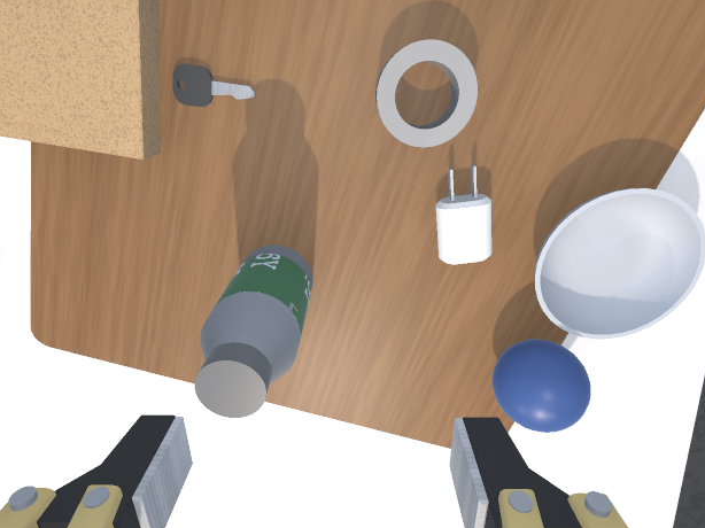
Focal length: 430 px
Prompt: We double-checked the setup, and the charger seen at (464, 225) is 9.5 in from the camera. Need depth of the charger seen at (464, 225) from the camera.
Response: 9.5 in

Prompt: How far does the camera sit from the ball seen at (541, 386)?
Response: 9.7 in

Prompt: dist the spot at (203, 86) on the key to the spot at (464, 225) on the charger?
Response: 6.4 in

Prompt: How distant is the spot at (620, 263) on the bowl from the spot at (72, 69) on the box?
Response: 12.7 in

